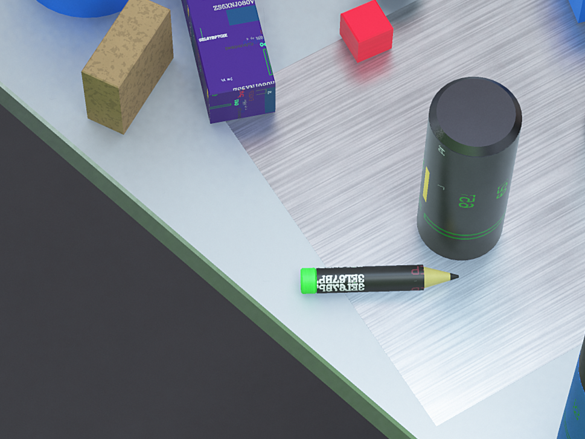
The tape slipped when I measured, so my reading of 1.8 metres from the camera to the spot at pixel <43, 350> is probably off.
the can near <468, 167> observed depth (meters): 1.31
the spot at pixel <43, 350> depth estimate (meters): 2.37
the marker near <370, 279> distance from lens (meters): 1.39
